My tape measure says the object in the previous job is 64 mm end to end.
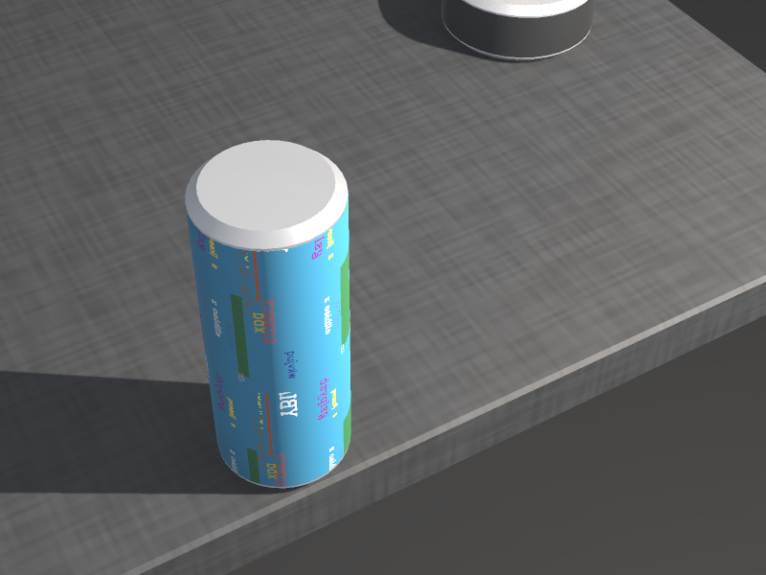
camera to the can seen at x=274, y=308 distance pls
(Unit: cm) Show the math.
Physical span ≈ 5.1 cm
Edge pixels: (200, 315), (348, 312)
Span in the image = √((348 − 200)² + (315 − 312)²) = 148 px
Focal length ≈ 1260 px
Distance = focal length × physical span ÷ span in the image = 1260 × 5.1 ÷ 148 = 43.4 cm
